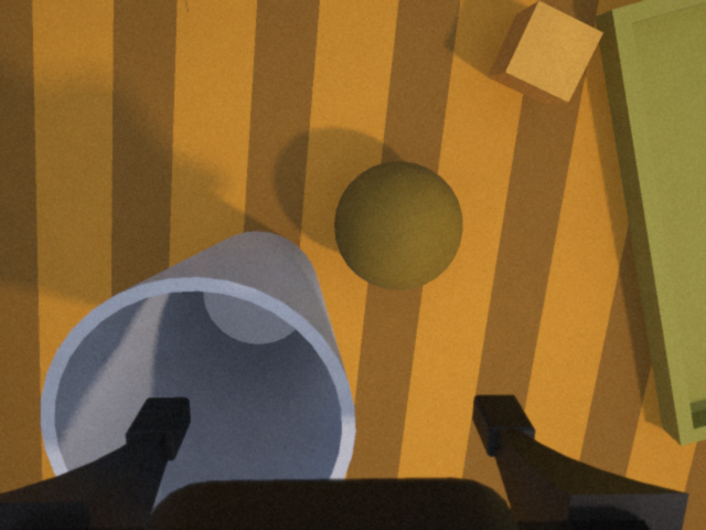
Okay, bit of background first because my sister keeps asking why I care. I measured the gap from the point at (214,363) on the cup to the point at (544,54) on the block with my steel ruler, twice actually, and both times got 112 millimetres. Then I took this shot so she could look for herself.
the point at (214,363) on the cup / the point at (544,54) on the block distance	112 millimetres
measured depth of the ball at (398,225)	136 millimetres
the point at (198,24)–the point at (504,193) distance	94 millimetres
